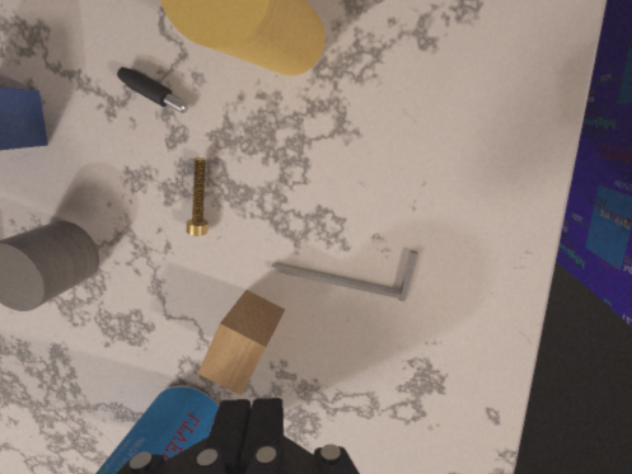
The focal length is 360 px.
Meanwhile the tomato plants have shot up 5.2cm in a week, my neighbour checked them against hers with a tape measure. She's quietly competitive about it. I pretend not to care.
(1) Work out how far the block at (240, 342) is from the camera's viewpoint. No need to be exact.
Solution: approx. 18cm
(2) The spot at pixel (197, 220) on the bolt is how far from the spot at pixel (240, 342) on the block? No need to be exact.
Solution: approx. 7cm
